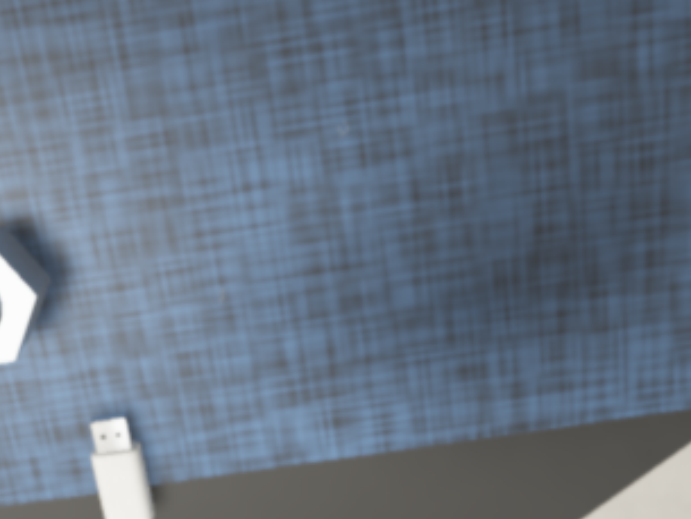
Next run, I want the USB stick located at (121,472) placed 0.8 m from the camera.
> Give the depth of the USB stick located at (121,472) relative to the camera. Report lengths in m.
0.233
